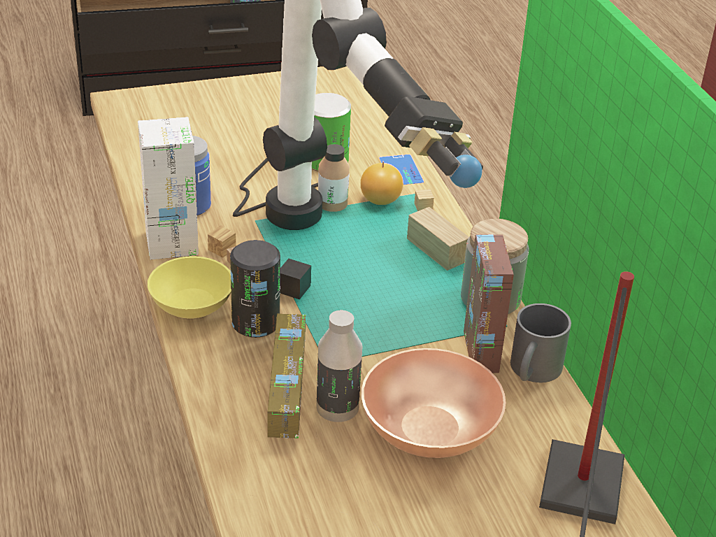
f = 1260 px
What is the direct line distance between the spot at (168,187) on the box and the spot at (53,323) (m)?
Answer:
around 1.1m
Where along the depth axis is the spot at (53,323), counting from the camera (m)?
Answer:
around 2.76m
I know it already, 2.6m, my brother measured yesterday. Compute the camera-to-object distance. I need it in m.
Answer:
2.6m
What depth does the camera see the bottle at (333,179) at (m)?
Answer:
around 1.8m
